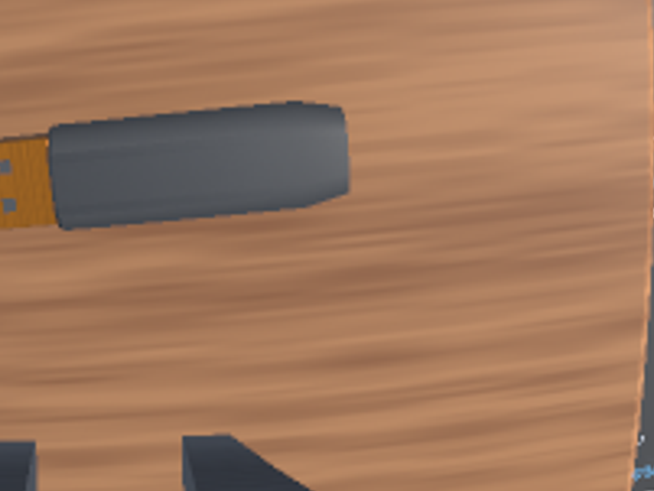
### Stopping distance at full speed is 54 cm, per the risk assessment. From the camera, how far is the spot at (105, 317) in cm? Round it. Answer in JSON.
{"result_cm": 14}

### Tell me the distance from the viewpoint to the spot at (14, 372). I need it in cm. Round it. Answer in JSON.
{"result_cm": 14}

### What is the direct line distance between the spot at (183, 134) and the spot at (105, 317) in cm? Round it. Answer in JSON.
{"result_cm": 3}

